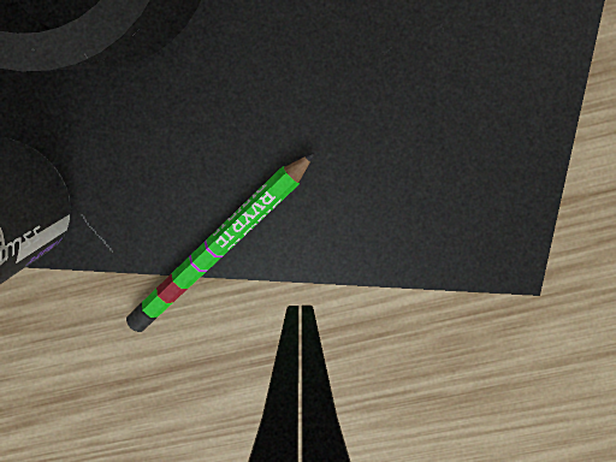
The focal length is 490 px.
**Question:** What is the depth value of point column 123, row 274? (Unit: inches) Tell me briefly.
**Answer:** The camera is 8.8 in from point column 123, row 274.

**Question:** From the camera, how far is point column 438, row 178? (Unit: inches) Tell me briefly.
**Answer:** Roughly 8 in from the viewpoint.

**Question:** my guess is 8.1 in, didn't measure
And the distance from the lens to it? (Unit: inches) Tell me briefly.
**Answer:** 8 in, roughly.

